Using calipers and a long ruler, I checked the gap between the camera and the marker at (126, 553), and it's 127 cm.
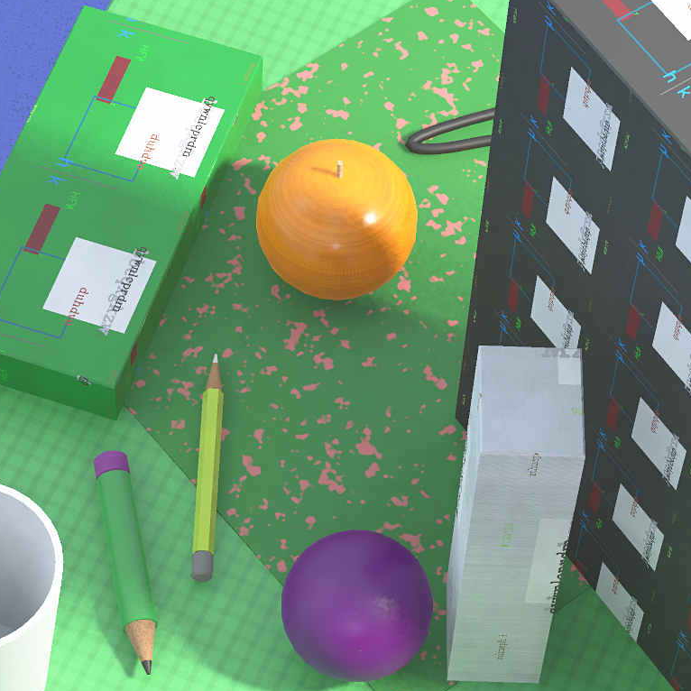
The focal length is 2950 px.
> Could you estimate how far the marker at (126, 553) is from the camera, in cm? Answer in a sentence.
The depth is 127 cm.
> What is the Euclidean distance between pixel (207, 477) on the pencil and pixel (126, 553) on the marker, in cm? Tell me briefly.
Straight line: 5 cm.
